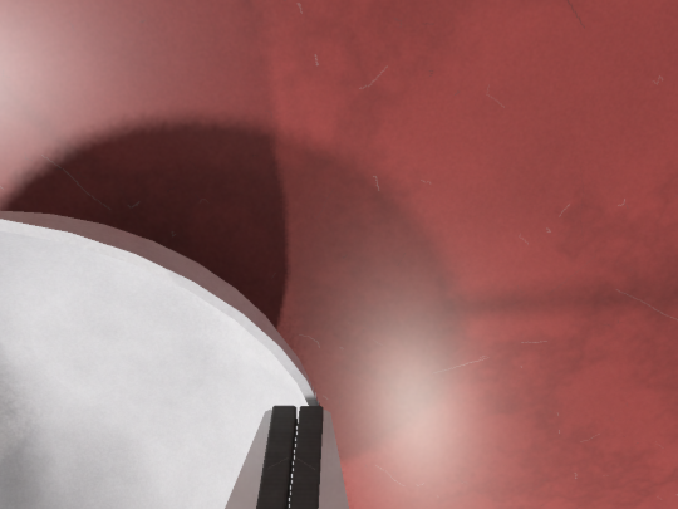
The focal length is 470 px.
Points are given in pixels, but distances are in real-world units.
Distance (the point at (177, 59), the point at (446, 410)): 16 cm
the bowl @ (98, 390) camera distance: 19 cm
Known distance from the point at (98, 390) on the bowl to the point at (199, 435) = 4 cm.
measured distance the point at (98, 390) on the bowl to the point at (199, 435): 4 cm
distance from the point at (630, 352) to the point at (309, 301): 11 cm
